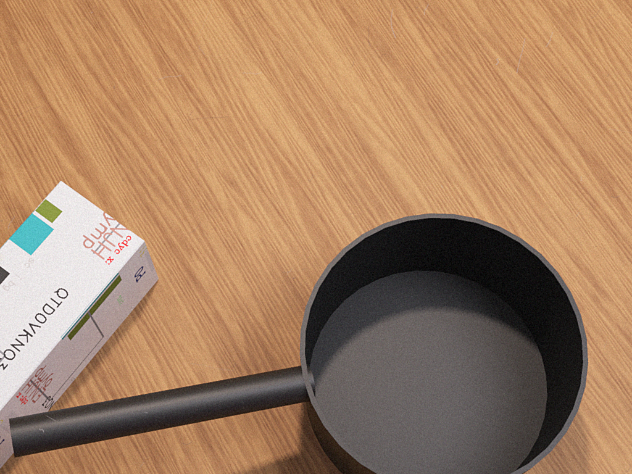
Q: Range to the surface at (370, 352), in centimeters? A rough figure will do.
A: The surface at (370, 352) sits 75 cm from the camera.
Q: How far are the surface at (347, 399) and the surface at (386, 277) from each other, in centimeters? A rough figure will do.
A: The distance from the surface at (347, 399) to the surface at (386, 277) is 9 cm.
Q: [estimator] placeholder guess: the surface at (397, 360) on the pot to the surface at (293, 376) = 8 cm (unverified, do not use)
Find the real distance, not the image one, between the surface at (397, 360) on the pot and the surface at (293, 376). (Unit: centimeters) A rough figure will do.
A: The vector from the surface at (397, 360) on the pot to the surface at (293, 376) has a length of 12 cm.
